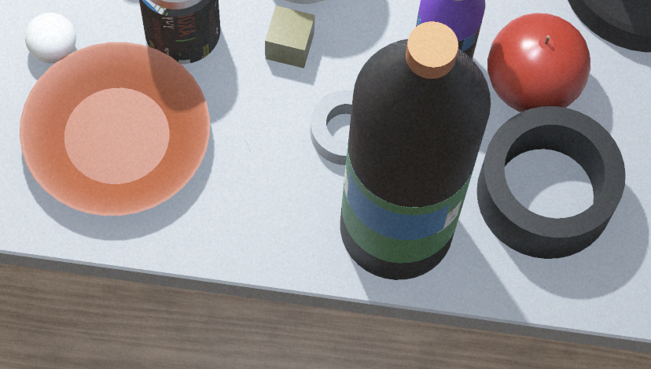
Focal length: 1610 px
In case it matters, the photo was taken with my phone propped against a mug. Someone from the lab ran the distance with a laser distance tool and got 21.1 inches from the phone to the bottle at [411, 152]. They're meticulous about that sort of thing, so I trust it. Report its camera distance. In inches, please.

21.1 inches

